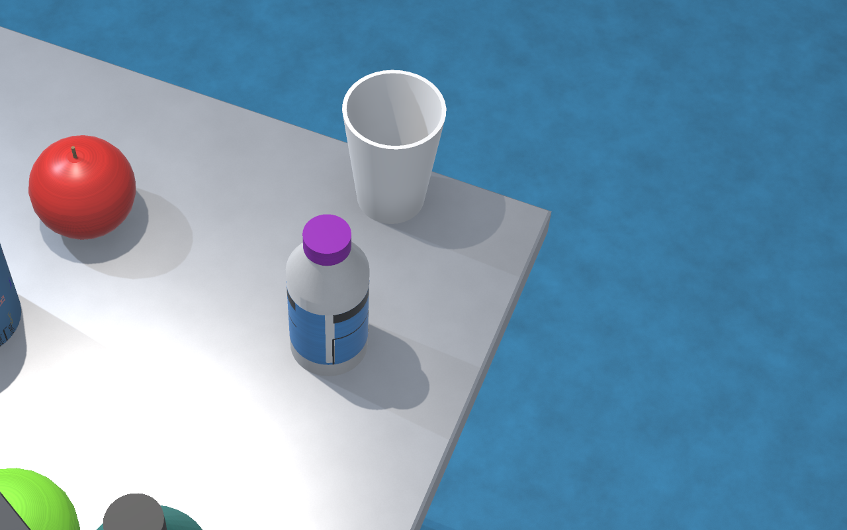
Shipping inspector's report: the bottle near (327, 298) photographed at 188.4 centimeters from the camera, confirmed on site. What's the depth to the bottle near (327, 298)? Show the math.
Depth = 188.4 cm, as given
So the depth is 188.4 cm.
